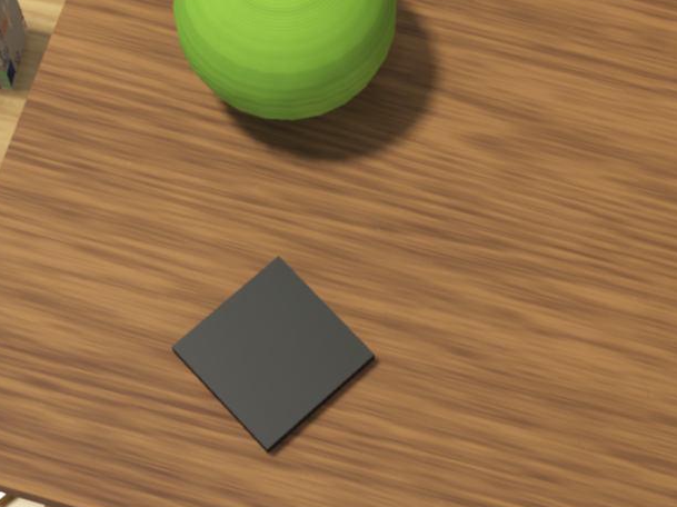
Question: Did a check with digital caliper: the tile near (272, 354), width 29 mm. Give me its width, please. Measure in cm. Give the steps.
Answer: True size ≈ 2.9 cm (your figure)
There's nothing to calculate: the width is 2.9 cm.
